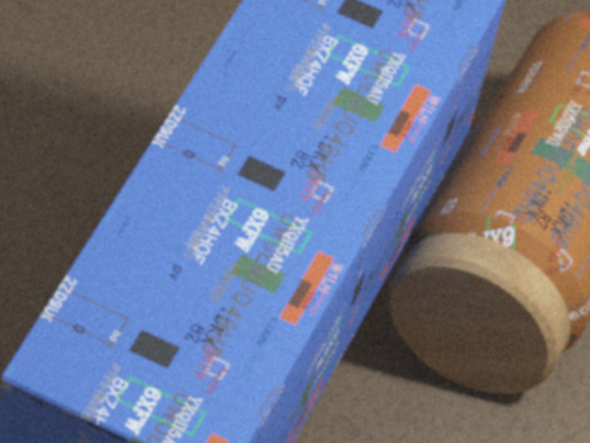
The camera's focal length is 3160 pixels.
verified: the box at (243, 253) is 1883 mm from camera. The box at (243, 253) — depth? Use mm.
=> 1883 mm
